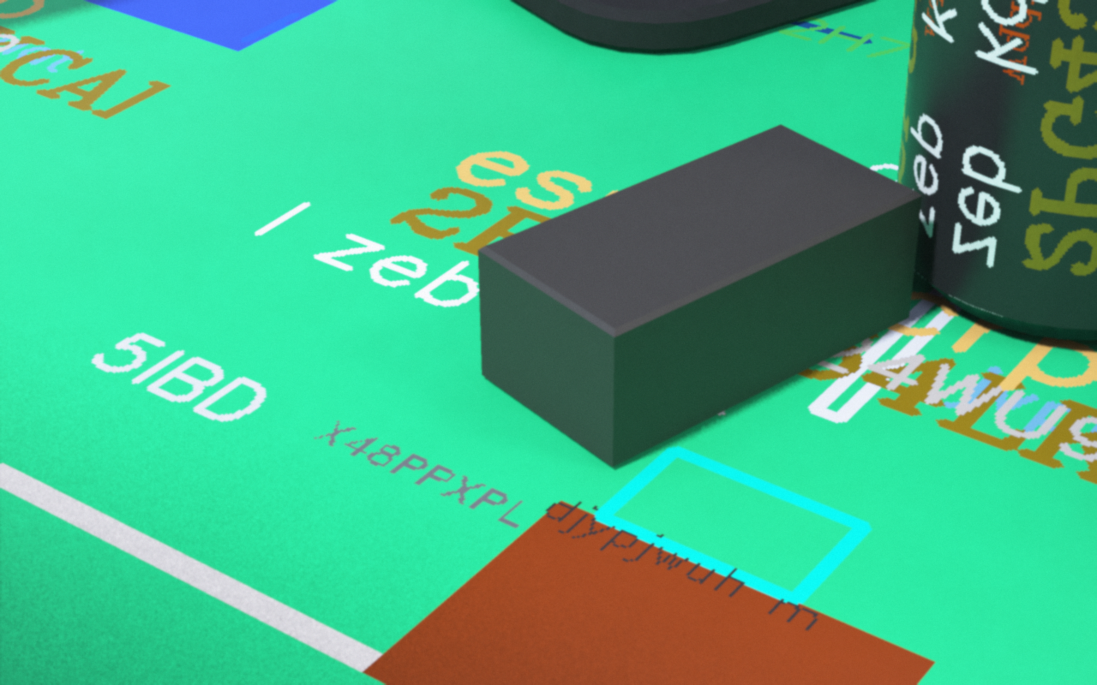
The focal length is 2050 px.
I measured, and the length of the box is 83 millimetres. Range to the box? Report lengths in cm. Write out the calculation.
True size ~ 8.3 cm (as stated)
Opposite edges: (490, 380), (921, 203)
Size in pixels = sqrt((921 - 490)**2 + (380 - 203)**2) = 466 px
Distance = focal length * true size / size in pixels = 2050 * 8.3 / 466 = 36.5 cm
